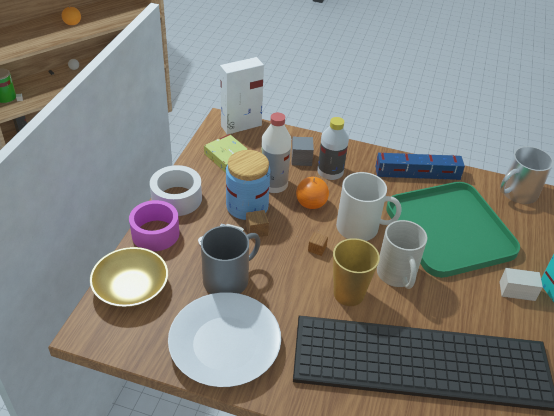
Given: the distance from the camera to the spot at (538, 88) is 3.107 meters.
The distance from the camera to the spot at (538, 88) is 3.107 meters.
